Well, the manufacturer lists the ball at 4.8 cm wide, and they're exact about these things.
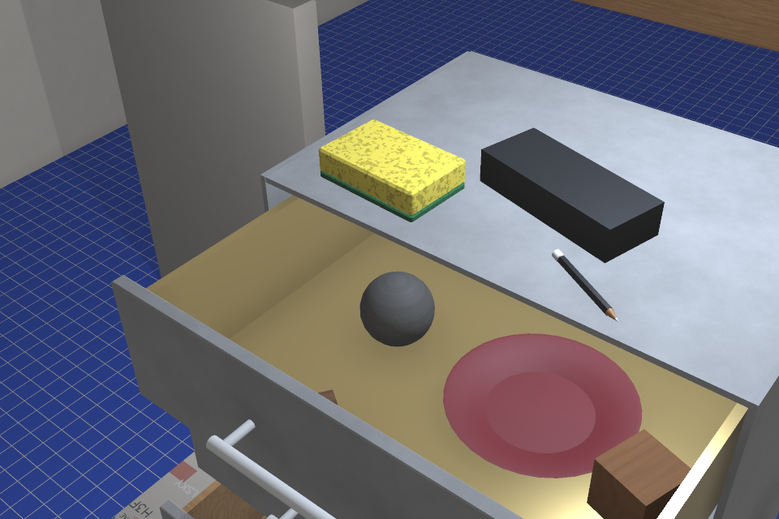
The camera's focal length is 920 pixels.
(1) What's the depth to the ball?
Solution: Approx. 58.4 cm
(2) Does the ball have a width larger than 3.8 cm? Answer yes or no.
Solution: Yes
